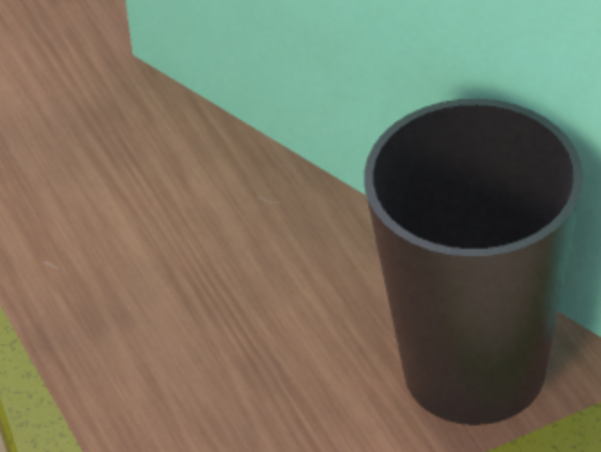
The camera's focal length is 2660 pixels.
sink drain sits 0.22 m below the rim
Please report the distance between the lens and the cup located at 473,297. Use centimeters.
87 centimeters
